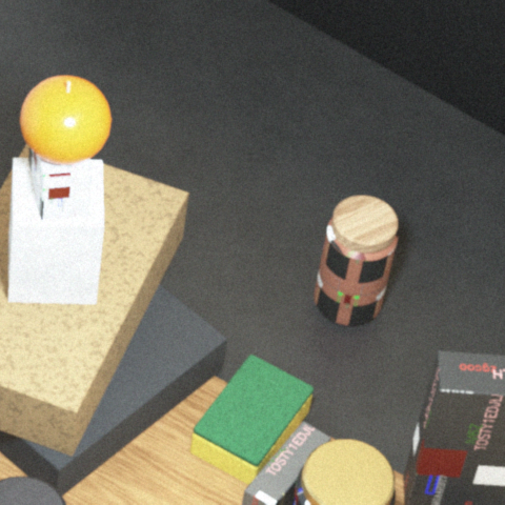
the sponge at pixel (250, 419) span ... 0.1 meters
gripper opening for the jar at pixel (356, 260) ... 0.06 meters
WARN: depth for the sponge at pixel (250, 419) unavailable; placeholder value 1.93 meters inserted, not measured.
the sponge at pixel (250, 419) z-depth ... 2.09 meters
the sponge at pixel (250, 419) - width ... 0.07 meters
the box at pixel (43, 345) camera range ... 2.03 meters
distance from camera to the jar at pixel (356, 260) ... 2.14 meters
